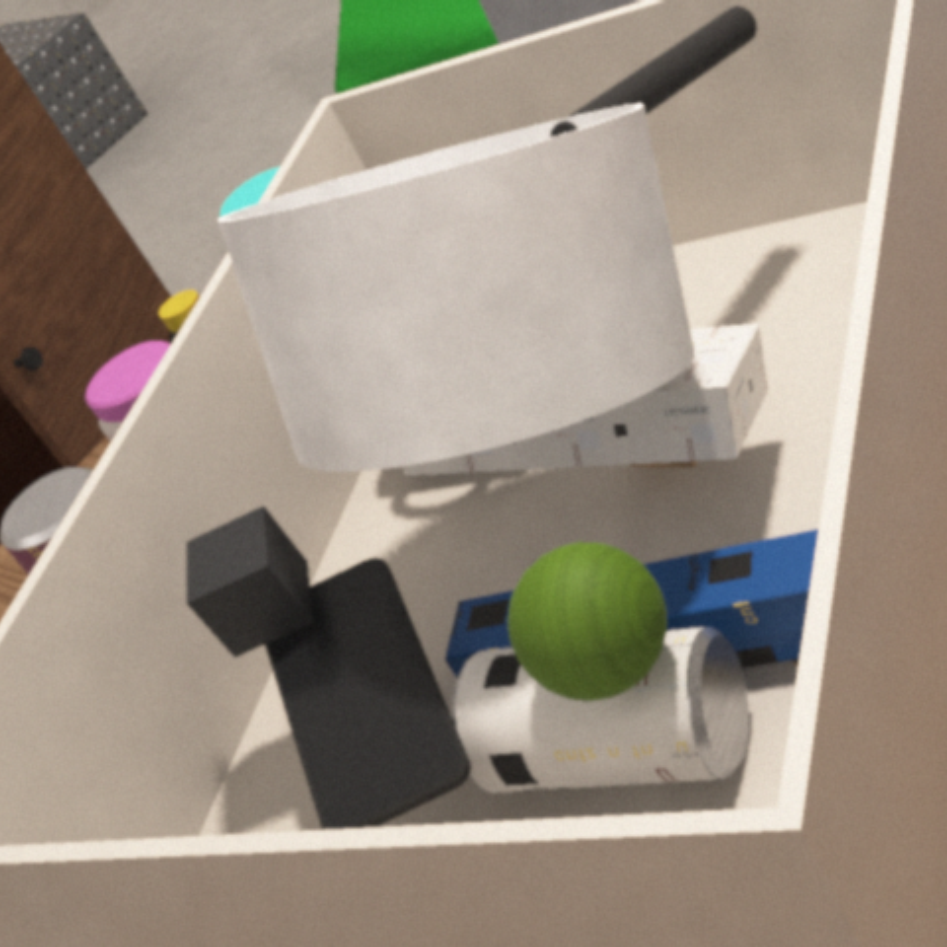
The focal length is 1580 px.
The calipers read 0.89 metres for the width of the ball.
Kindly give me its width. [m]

0.89 metres can't be right. It looks like about 0.064 metres.

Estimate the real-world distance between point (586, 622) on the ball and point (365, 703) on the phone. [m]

approx 0.145 metres

